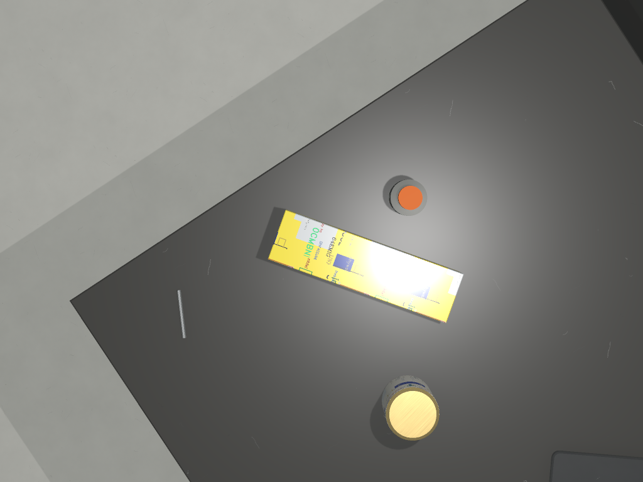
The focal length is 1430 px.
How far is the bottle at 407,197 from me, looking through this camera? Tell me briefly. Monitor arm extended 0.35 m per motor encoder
Approximately 1.77 m.
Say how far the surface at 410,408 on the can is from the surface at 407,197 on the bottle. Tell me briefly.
They're about 0.26 m apart.
